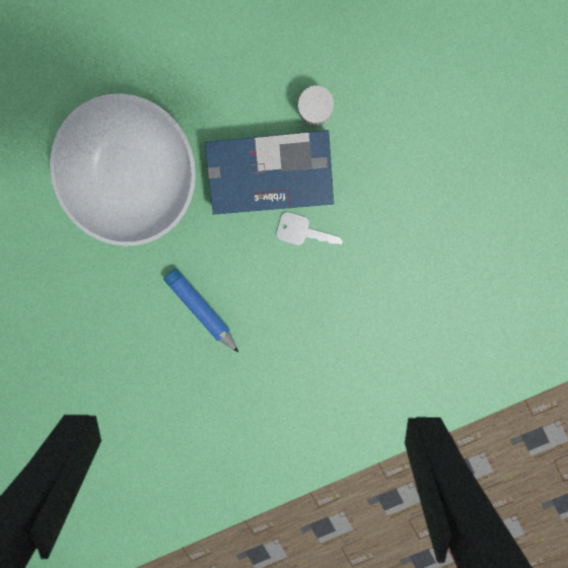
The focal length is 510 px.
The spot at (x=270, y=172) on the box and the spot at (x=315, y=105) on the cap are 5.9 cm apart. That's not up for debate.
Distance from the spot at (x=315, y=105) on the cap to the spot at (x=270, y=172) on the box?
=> 5.9 cm
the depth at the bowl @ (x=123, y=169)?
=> 41.9 cm
